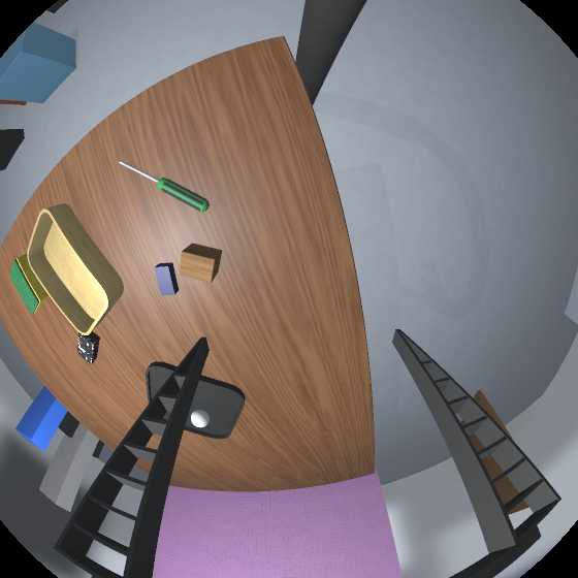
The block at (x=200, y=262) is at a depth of 24.4 centimetres.
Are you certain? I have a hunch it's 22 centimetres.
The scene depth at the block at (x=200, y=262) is 24.4 centimetres.
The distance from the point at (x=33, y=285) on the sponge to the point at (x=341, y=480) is 116.9 centimetres.
